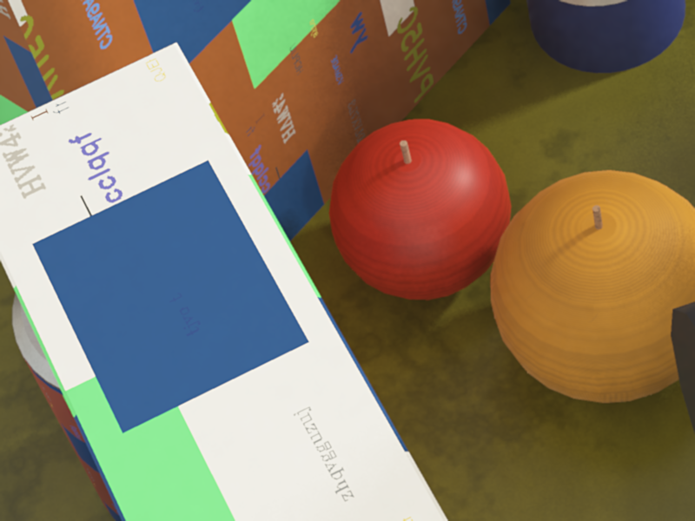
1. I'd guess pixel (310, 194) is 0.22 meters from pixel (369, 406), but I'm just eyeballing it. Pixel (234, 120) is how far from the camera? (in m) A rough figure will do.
around 0.79 meters
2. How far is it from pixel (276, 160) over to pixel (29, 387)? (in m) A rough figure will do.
around 0.12 meters
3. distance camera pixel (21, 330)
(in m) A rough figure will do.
around 0.73 meters
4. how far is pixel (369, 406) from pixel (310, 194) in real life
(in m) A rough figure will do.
around 0.39 meters
